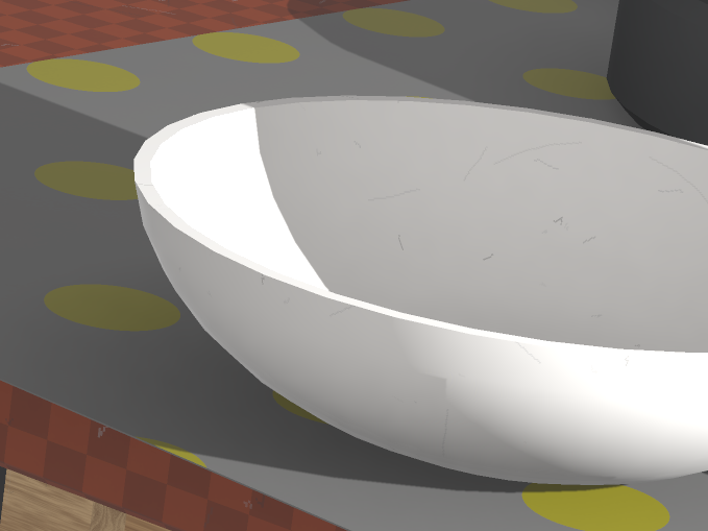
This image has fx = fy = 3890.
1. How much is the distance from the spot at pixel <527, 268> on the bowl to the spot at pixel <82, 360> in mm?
96 millimeters.
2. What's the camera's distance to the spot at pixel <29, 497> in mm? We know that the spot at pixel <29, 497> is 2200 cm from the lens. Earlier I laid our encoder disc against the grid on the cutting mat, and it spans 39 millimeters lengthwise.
2200 cm can't be right. It looks like about 2180 millimeters.
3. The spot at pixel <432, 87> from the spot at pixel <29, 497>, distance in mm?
1294 millimeters.
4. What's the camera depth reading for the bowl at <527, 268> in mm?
747 millimeters.
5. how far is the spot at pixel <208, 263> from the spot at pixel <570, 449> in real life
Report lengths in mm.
68 millimeters.
